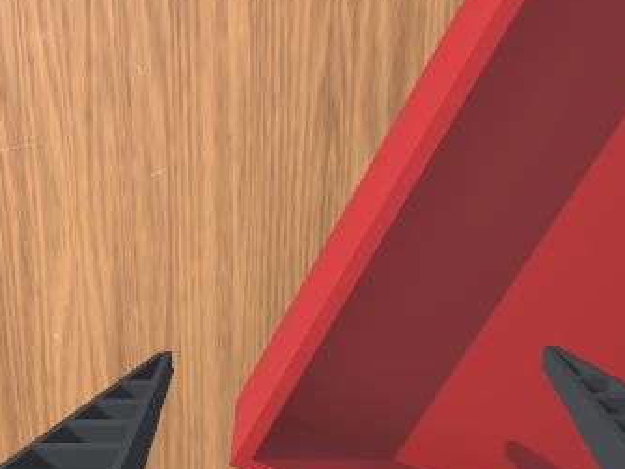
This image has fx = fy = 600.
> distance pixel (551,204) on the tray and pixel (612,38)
69 mm
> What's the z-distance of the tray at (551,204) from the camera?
255 mm
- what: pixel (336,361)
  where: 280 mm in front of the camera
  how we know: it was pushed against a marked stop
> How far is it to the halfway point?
140 mm
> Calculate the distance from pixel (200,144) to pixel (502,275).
144 mm
